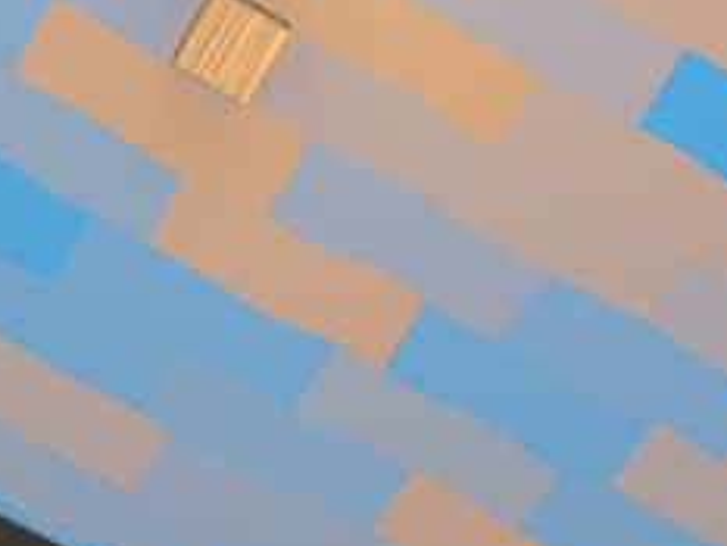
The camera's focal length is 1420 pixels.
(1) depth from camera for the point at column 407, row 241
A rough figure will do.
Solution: Around 40 cm.
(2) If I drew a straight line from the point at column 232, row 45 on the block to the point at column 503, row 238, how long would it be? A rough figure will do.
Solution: Looks like 10 cm.
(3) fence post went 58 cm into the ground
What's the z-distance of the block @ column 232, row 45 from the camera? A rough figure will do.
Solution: The camera is 36 cm from the block @ column 232, row 45.
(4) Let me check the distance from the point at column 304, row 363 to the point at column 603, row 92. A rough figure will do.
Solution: They're about 11 cm apart.
